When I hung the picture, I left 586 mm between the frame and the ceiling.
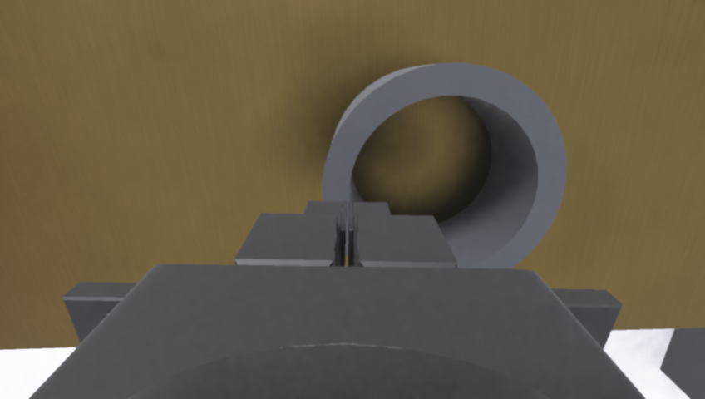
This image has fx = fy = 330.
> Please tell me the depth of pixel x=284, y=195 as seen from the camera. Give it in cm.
18.7cm
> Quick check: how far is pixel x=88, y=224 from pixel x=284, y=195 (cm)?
11.8cm
